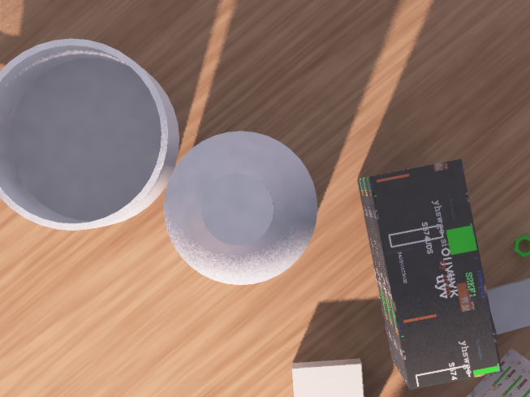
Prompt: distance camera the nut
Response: 47.2 inches.

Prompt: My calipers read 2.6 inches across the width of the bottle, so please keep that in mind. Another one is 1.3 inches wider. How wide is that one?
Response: 3.9 inches.

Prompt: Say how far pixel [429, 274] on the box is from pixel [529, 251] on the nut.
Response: 7.7 inches.

